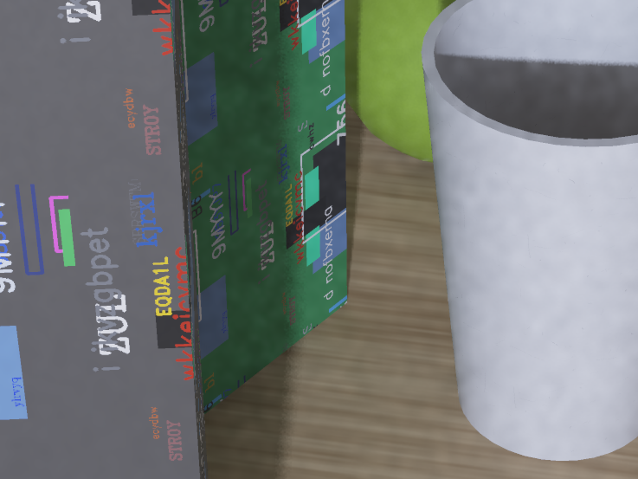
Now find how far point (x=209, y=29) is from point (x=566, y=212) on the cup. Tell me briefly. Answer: That's roughly 3.7 inches.
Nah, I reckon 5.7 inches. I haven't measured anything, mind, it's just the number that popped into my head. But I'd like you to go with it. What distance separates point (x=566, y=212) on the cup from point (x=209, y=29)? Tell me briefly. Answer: 3.7 inches or so.
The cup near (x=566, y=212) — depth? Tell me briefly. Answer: Somewhere near 21 inches.
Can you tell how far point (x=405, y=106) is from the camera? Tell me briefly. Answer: 26.1 inches or so.
